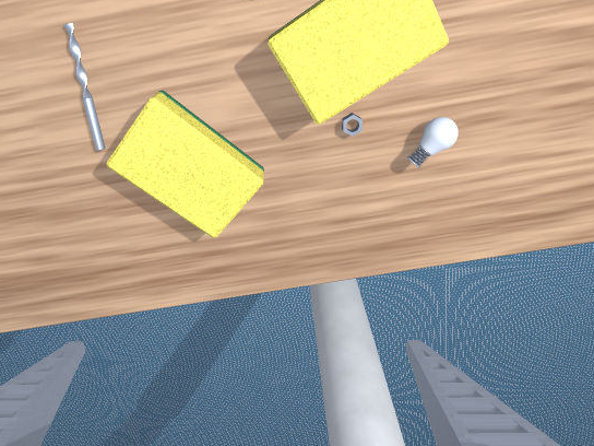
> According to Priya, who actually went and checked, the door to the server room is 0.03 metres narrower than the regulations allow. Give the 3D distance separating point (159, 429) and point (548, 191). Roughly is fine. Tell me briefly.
My estimate is 1.73 metres.
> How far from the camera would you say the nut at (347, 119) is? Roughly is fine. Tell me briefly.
Somewhere near 0.29 metres.
